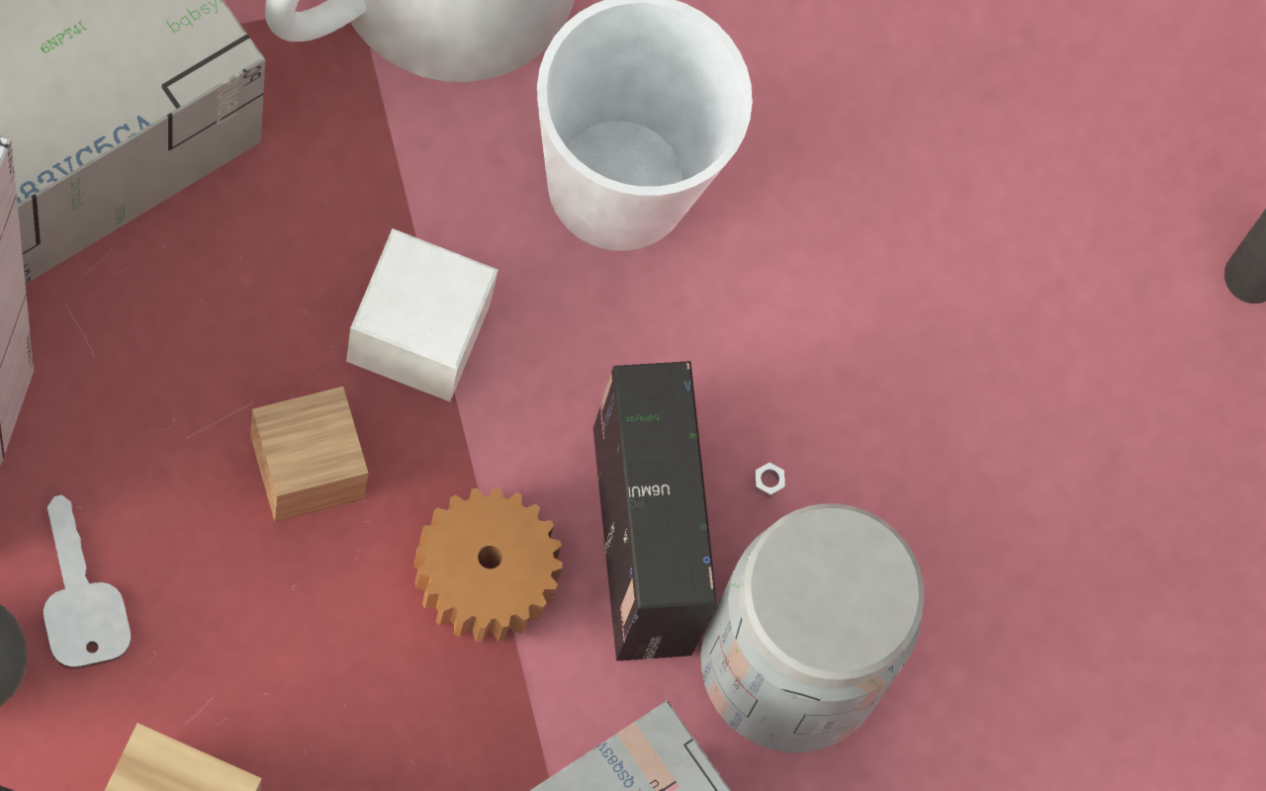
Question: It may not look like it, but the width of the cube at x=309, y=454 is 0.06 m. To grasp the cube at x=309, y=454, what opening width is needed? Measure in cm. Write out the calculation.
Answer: Actual size = 6.0 cm (your figure)
Answer: 6.0 cm
